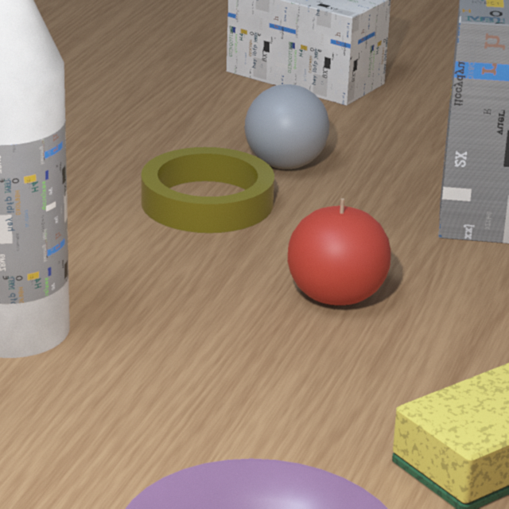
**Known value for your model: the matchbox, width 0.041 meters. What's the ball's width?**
It measures about 0.07 meters.

